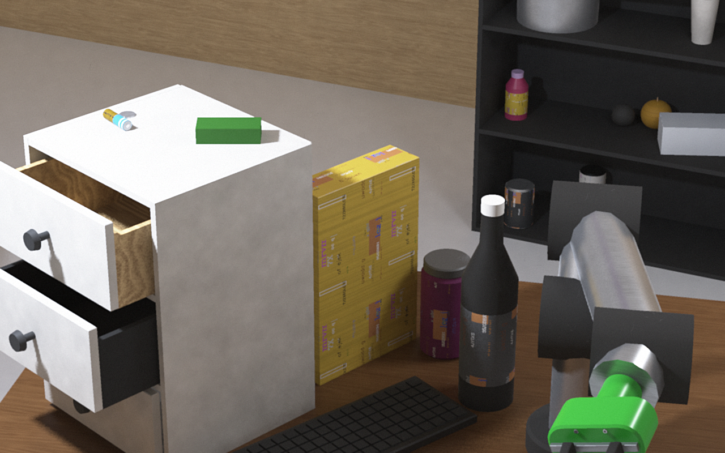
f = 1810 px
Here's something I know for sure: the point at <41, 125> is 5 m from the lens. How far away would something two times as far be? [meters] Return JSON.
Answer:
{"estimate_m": 10}
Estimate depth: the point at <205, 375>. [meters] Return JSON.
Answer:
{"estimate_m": 2.2}
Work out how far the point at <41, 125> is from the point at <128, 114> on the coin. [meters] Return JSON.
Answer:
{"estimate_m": 2.8}
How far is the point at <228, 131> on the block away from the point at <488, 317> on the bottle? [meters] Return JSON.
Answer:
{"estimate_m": 0.4}
